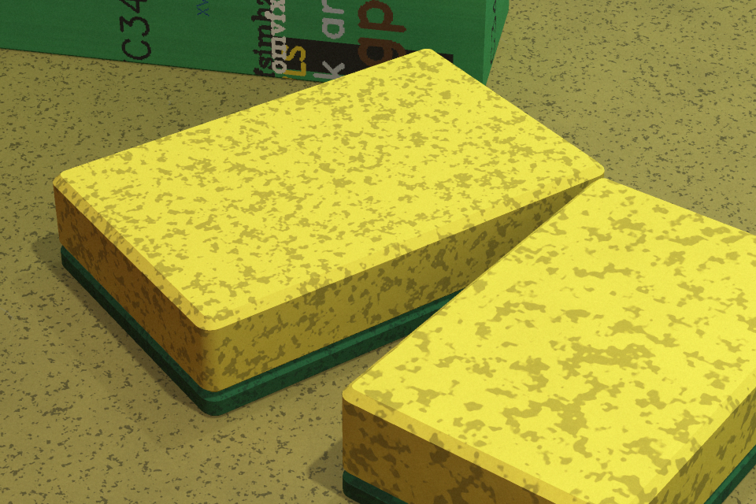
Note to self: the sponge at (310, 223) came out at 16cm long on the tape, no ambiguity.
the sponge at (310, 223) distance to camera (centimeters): 56.1
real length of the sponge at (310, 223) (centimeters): 16
